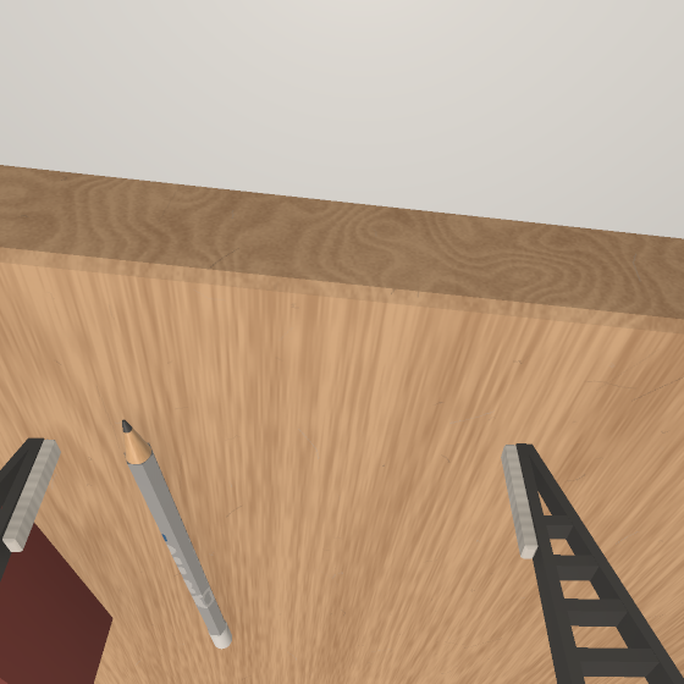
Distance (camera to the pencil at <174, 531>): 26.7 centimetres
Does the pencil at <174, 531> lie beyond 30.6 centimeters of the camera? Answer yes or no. no
